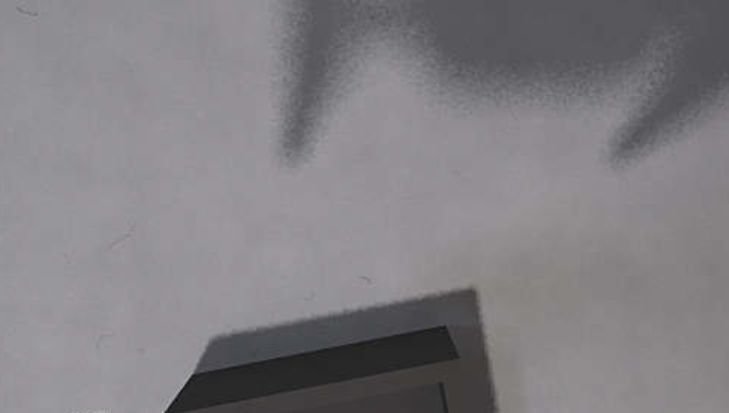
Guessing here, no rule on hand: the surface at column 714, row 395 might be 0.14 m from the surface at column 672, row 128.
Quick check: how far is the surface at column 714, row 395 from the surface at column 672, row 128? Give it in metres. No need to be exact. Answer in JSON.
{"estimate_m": 0.1}
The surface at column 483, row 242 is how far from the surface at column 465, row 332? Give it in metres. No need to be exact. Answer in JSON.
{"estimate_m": 0.03}
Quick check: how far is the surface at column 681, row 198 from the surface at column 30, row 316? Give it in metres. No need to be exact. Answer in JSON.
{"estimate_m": 0.24}
